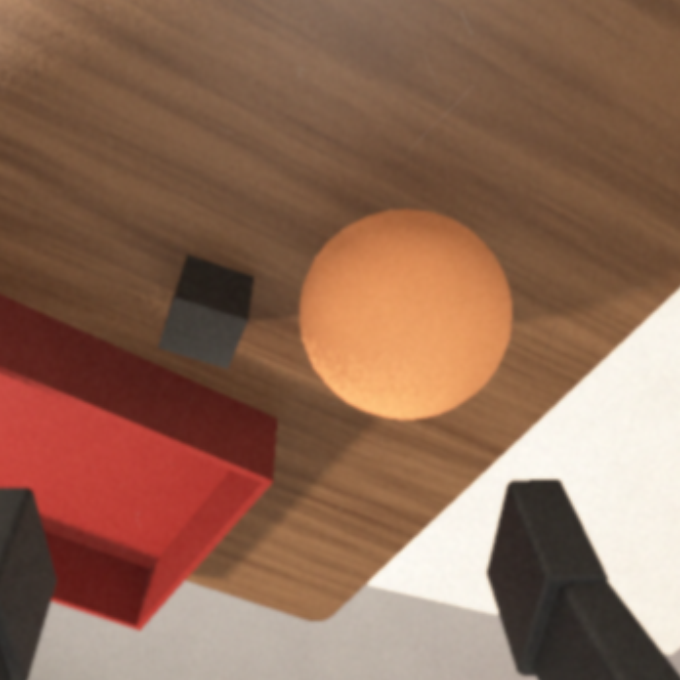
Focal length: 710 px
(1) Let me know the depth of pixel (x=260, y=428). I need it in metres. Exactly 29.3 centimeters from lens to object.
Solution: 0.293 m
